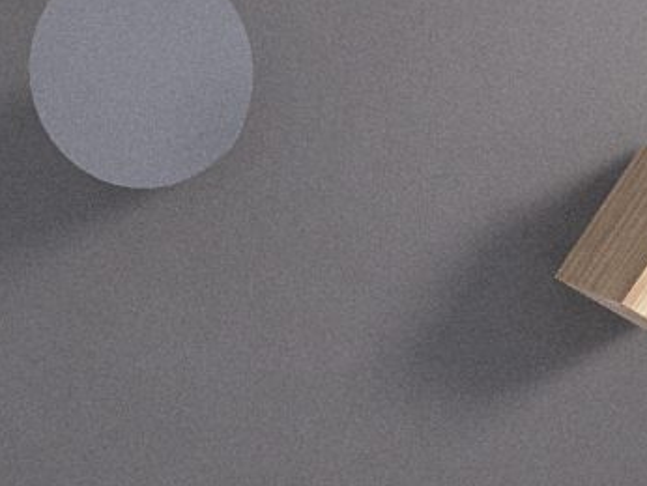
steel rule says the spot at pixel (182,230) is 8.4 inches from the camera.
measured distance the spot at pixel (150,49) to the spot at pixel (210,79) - 0.5 inches
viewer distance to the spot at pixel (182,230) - 8.4 inches
